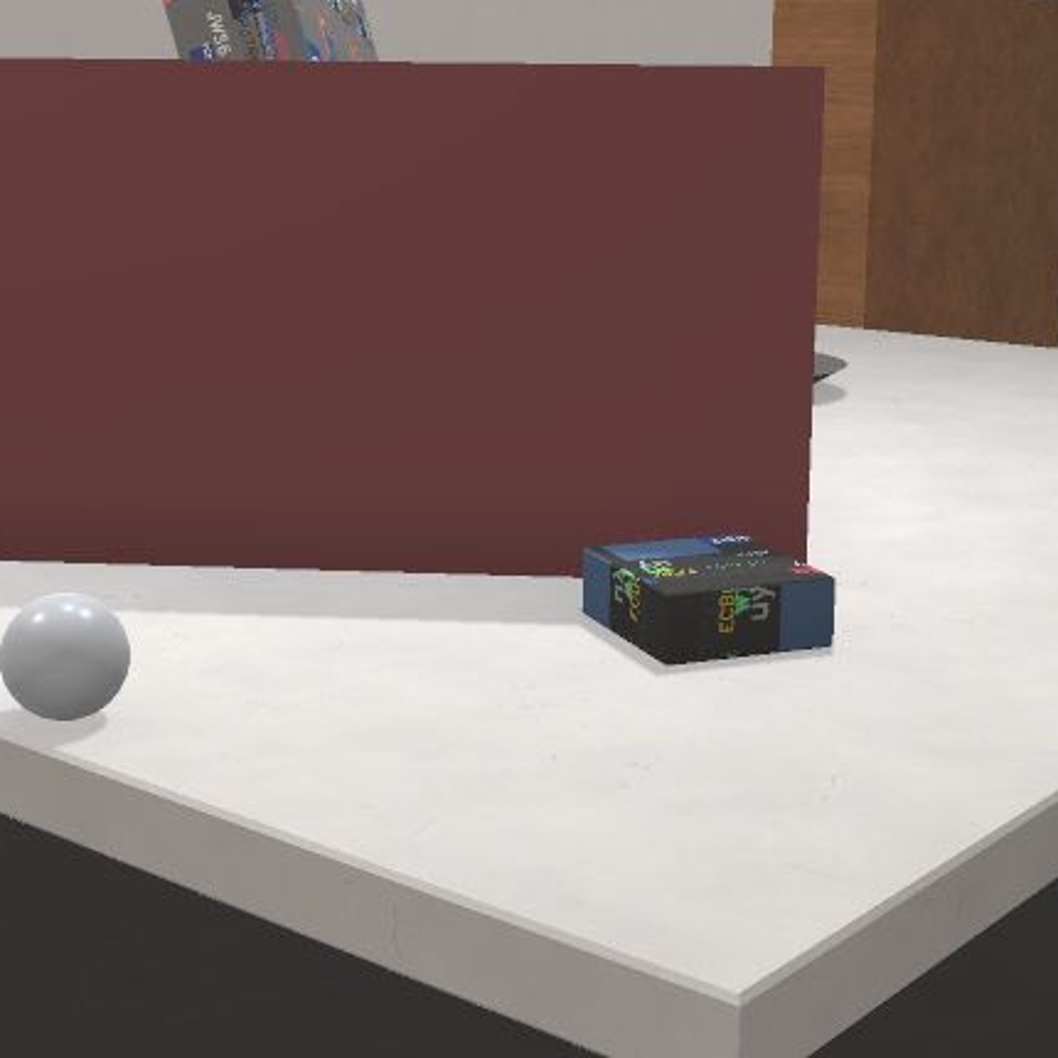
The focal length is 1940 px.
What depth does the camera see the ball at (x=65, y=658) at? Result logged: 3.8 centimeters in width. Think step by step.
Physical size ≈ 3.8 cm (given)
Edge pixels: (1, 656), (129, 656)
Size in pixels = 129 − 1 = 128 px
Distance from the camera = focal length × physical size / size in pixels = 1940 × 3.8 / 128 = 57.6 cm
